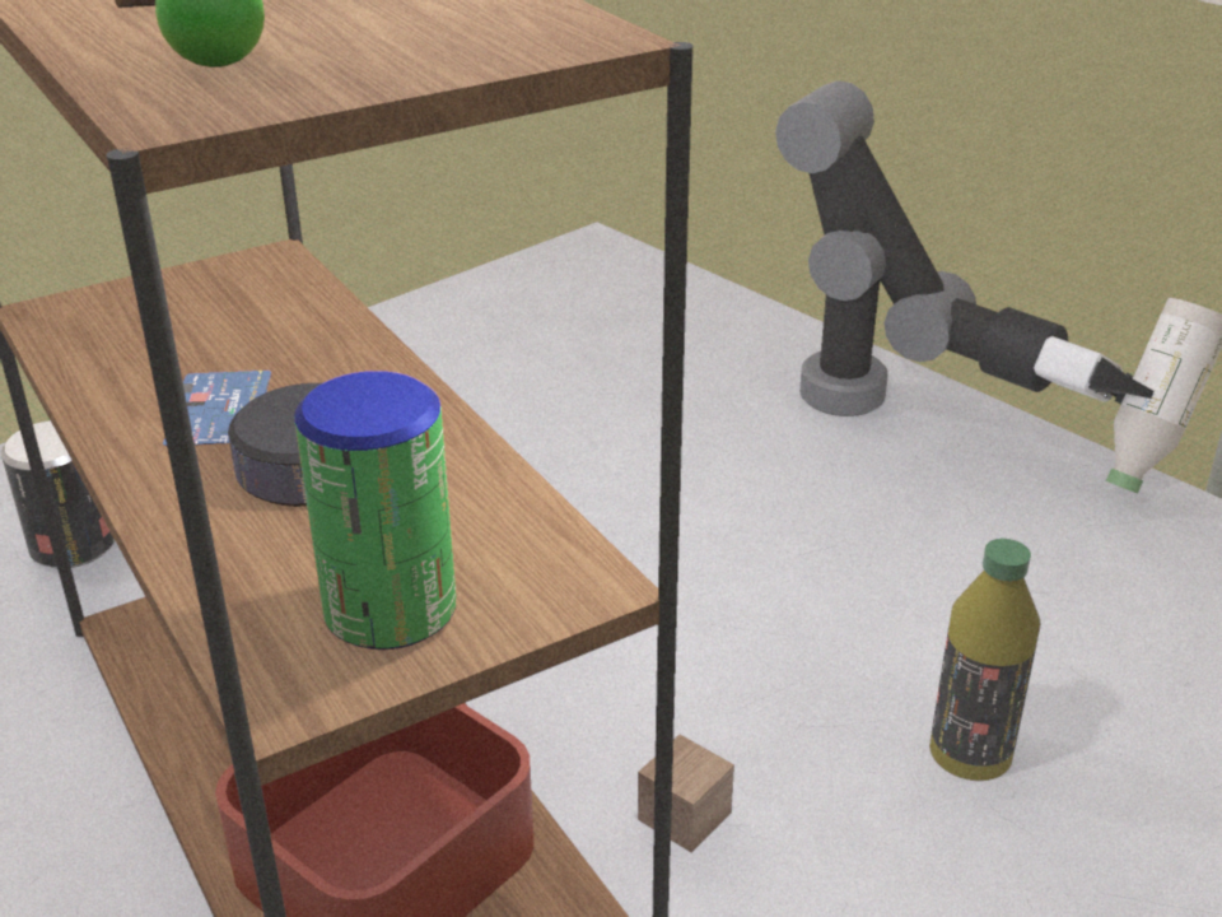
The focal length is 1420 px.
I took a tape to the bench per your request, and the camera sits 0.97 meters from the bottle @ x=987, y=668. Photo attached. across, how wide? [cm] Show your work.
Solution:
Distance: about 97.0 cm (from the question)
Edge pixels: (944, 650), (1031, 668)
Size in the image = sqrt((1031 - 944)^2 + (668 - 650)^2) = 89 px
True size = distance * size in the image / focal length = 97.0 * 89 / 1420 = 6.1 cm
